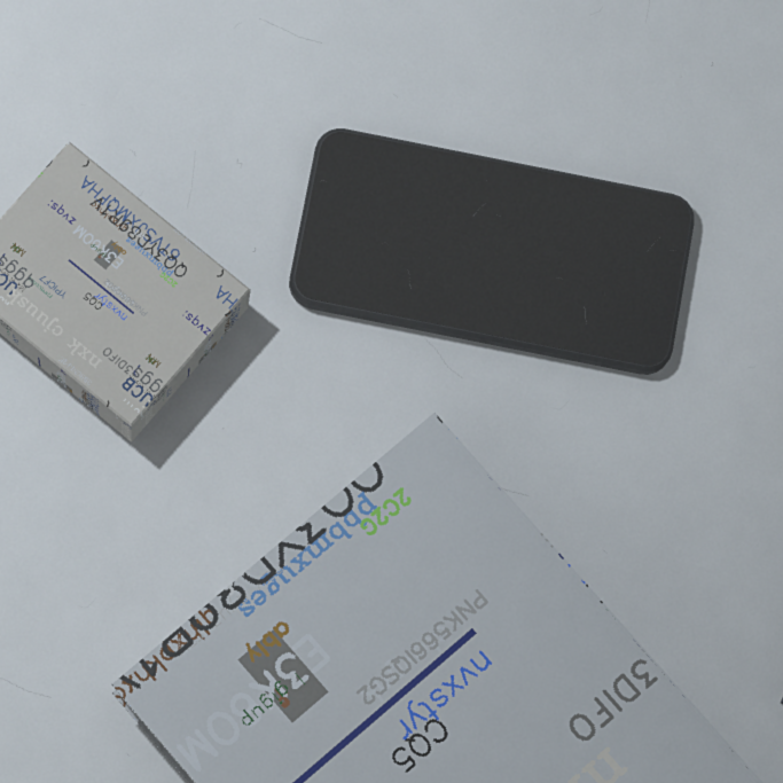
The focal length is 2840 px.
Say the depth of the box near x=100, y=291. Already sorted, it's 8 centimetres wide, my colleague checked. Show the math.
True size = 8.0 cm (given)
Edge pixels: (6, 213), (194, 368)
Apparent size = sqrt((194 - 6)**2 + (368 - 213)**2) = 244 px
Distance = focal length * true size / apparent size = 2840 * 8.0 / 244 = 93.1 cm
